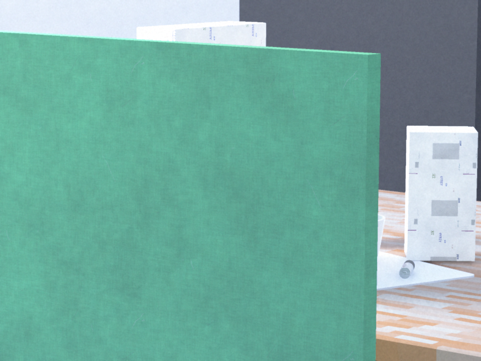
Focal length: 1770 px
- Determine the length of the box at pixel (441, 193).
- 0.17 m.
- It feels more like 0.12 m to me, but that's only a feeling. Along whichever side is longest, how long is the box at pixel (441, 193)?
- 0.17 m.
